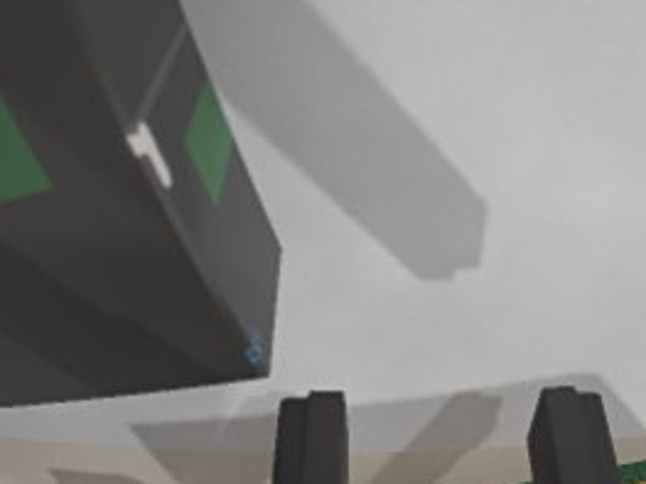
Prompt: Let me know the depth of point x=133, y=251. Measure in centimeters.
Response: That's 7.6 cm.

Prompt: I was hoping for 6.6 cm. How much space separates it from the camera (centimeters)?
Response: 7.6 cm or so.

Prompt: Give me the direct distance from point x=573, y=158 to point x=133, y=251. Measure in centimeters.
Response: My estimate is 6.5 cm.

